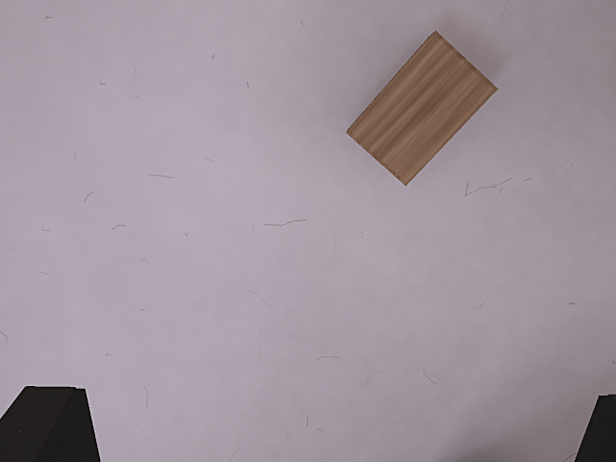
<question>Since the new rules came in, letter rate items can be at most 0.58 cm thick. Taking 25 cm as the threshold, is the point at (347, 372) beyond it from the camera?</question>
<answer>no</answer>
